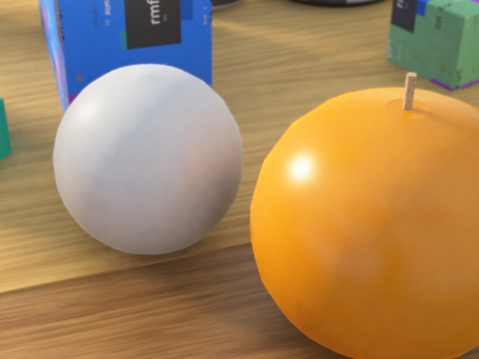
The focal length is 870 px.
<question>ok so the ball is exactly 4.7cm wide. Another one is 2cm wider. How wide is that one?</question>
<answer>6.7cm</answer>
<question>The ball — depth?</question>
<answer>Approx. 20cm</answer>
